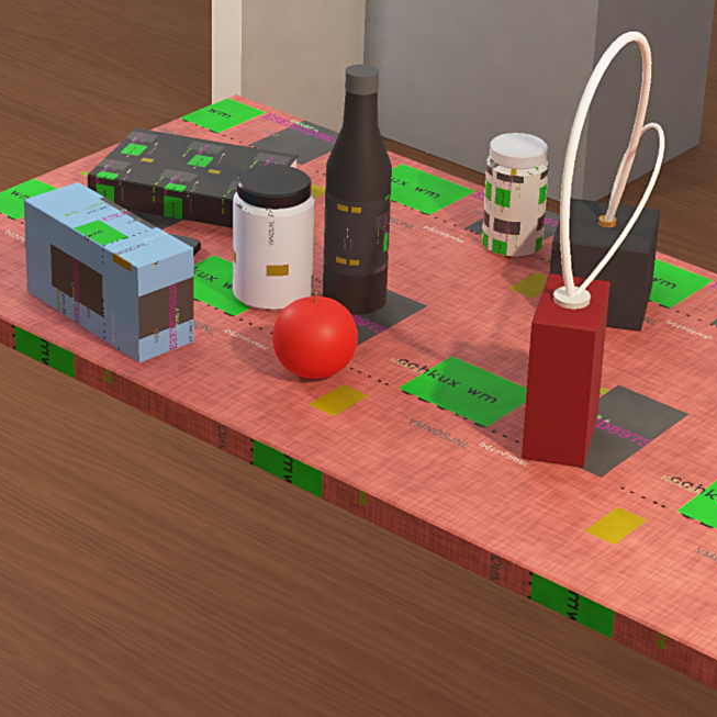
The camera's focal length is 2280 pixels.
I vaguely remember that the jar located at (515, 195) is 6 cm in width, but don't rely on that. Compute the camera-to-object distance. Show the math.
Actual size ≈ 5.9 cm
Endpoints: (484, 193), (545, 198)
Apparent size = √((545 - 484)² + (198 - 193)²) = 61 px
Distance from the camera = focal length · actual size / apparent size = 2280 · 5.9 / 61 = 220.5 cm
